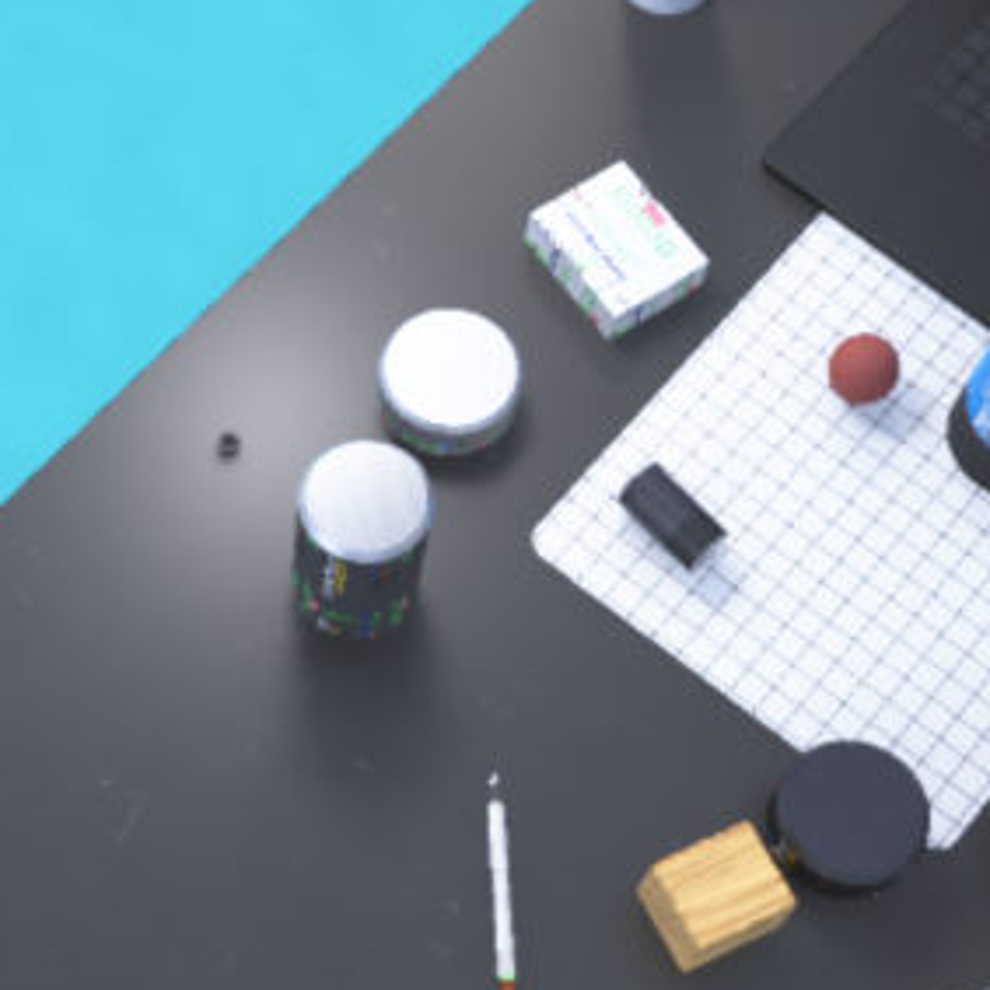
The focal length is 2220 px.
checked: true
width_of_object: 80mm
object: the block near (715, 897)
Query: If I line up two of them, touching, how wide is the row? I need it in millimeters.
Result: 160
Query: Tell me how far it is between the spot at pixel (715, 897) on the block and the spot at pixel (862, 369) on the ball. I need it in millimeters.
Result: 415
